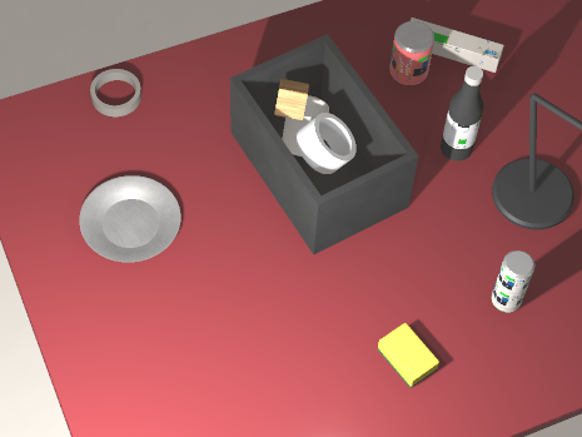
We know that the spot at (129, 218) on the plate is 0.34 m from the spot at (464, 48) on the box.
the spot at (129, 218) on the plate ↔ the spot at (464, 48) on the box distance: 0.34 m
